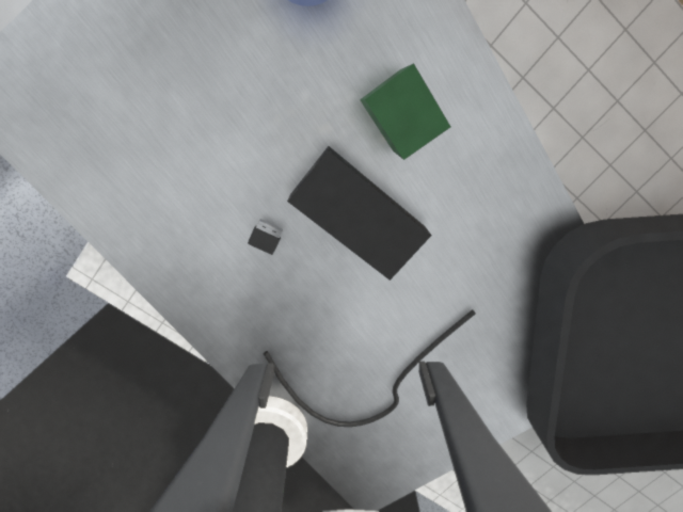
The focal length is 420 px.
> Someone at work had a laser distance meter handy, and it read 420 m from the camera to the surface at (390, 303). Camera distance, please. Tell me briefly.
I think there's been a mix-up: it looks like 423mm, not 420 m.
